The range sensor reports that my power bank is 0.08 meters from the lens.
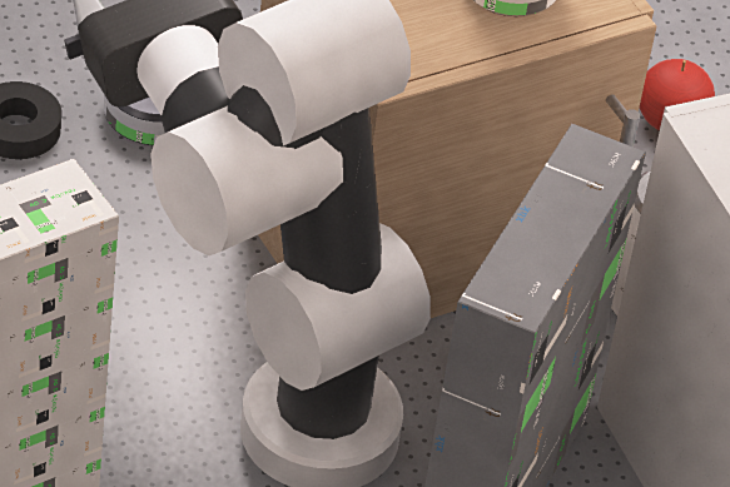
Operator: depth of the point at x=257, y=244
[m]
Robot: About 2.65 meters.
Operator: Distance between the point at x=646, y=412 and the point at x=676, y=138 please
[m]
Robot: About 0.24 meters.
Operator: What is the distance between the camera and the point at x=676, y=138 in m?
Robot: About 2.33 meters.
